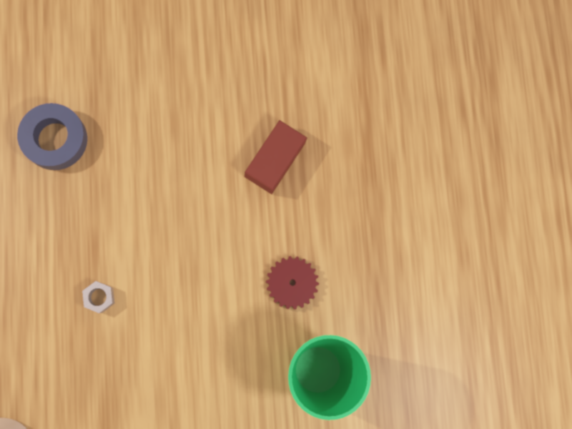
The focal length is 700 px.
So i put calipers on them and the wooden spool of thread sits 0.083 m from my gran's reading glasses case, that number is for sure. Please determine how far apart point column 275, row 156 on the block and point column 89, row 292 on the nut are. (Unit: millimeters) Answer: 214
